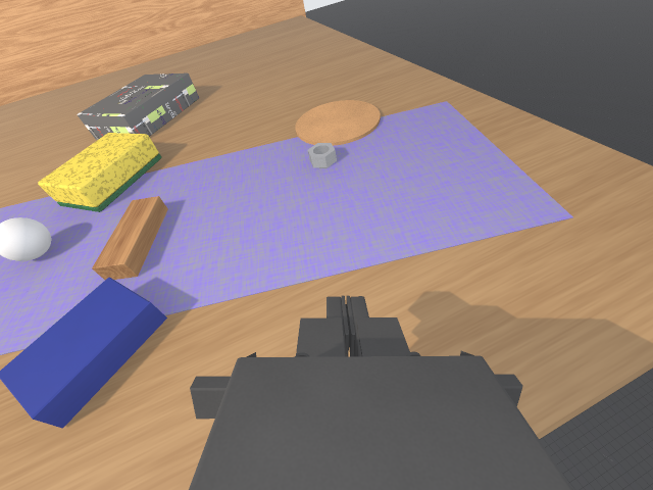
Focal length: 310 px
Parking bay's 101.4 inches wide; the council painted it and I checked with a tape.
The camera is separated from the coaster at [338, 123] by 14.7 inches.
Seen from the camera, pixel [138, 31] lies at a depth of 27.1 inches.
